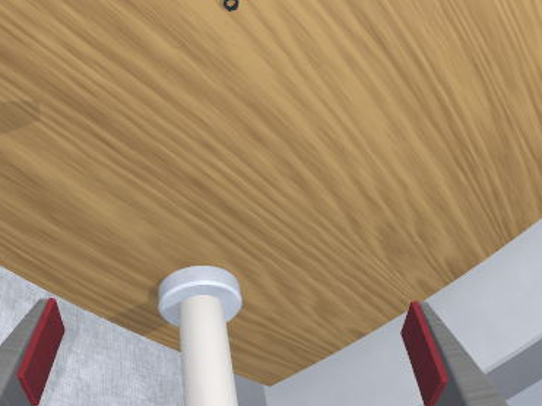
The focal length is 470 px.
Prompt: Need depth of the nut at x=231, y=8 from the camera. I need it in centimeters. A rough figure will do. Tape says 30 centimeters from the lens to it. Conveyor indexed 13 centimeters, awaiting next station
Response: 30 centimeters

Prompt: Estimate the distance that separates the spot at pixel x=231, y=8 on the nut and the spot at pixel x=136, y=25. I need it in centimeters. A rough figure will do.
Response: 7 centimeters

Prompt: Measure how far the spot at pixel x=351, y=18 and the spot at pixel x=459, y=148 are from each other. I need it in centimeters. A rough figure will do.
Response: 19 centimeters

